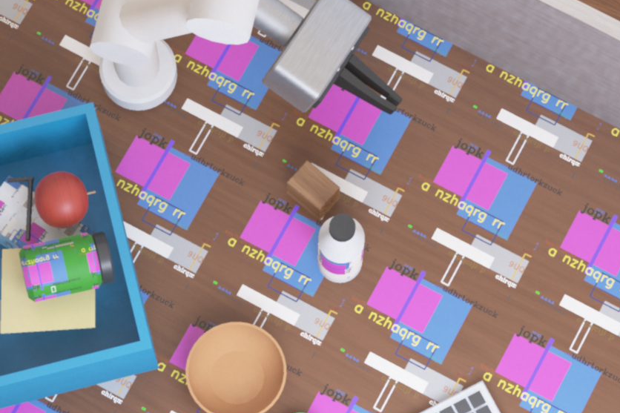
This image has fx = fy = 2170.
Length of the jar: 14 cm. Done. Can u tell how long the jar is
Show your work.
True span: about 14.0 cm (as stated)
No estimate is needed, so the answer is 14.0 cm.
